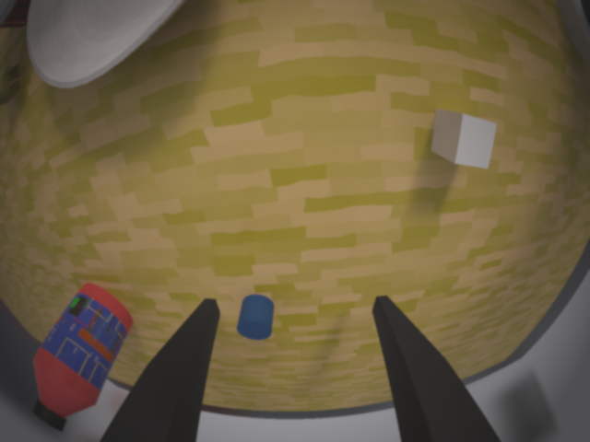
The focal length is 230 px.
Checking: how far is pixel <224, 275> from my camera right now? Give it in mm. roughly 142 mm
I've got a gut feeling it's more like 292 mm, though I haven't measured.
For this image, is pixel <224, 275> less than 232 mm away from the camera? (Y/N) Y
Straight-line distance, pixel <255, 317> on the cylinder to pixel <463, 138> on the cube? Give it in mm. roughly 145 mm
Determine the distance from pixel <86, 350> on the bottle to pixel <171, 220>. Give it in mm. roughly 141 mm
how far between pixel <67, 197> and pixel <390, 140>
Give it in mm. roughly 214 mm
